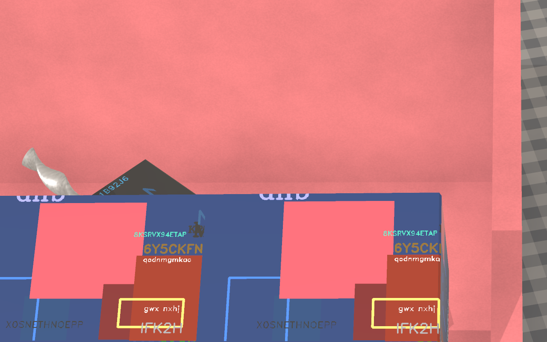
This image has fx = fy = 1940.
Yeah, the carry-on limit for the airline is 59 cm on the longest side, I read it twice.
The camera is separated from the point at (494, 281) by 66 cm.
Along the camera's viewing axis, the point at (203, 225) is 65 cm out.
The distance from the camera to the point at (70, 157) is 88 cm.
